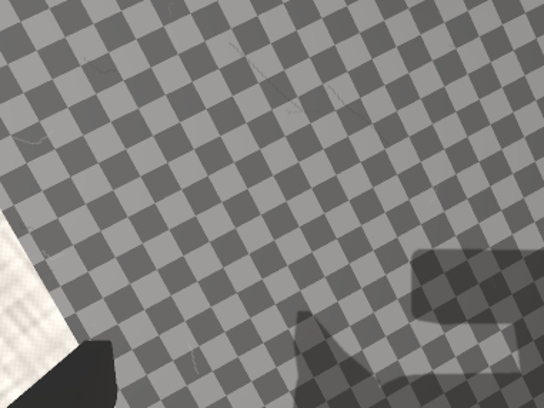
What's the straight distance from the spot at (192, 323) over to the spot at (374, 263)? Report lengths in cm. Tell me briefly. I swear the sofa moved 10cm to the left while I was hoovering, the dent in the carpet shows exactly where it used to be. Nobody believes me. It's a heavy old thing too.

Roughly 7.8cm in a straight line.

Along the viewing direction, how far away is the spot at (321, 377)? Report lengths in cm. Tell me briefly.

The depth is 24.3cm.

